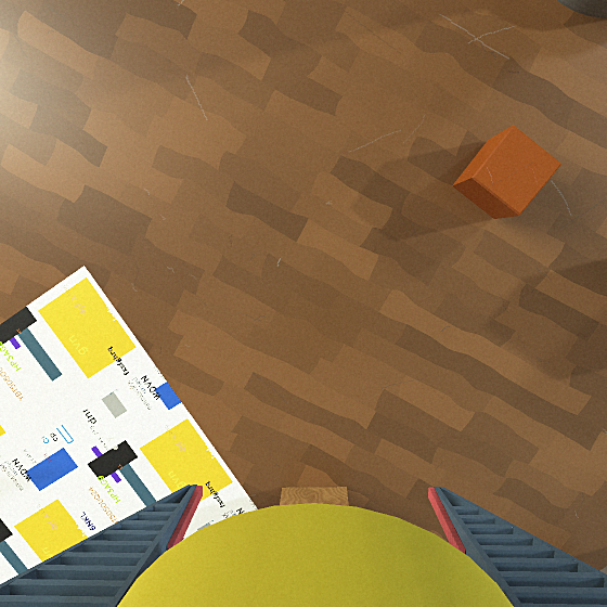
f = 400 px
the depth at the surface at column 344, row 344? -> 0.235 metres.
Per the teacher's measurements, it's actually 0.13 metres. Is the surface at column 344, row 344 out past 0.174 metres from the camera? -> No.
